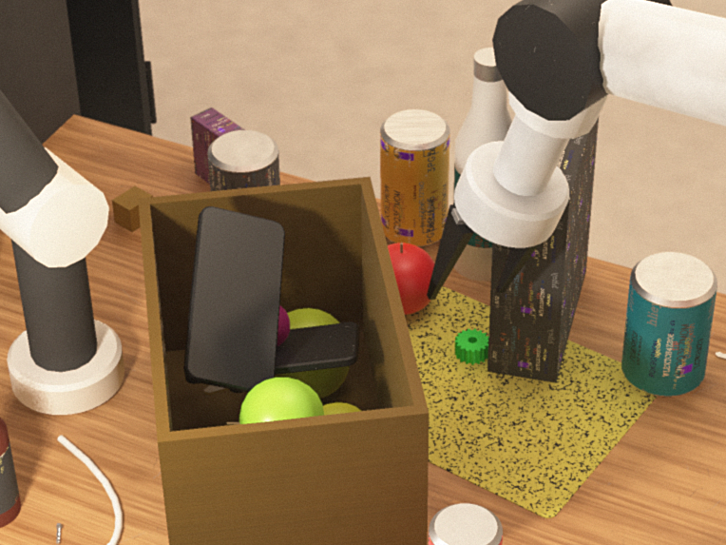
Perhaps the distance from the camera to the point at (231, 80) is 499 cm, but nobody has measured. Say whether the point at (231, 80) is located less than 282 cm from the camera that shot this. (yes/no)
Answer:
no
